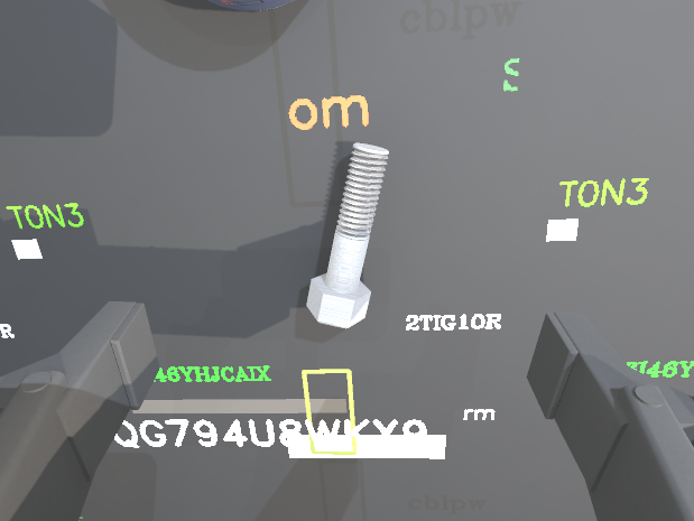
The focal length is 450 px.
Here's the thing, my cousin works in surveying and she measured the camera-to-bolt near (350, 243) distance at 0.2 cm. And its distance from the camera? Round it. I think there's been a mix-up: it looks like 0.2 m, not 0.2 cm.
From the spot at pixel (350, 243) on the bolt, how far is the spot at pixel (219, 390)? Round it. 0.12 m
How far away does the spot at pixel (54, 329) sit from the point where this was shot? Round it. 0.25 m
